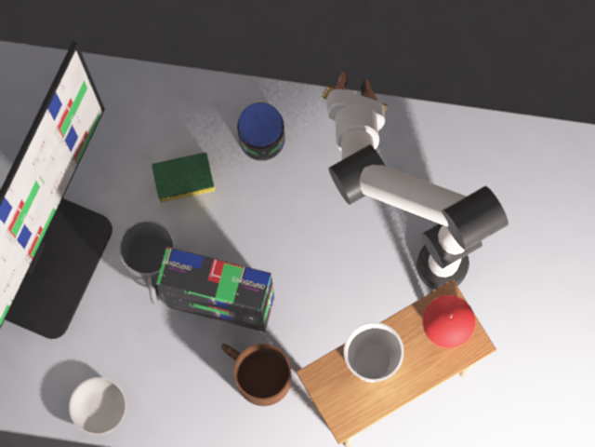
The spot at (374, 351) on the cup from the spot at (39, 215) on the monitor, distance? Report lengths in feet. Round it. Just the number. 2
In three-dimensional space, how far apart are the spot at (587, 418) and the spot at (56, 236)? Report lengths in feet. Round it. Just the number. 3
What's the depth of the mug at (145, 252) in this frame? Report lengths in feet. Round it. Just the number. 9
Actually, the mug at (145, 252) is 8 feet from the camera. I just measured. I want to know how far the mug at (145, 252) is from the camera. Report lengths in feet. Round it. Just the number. 8
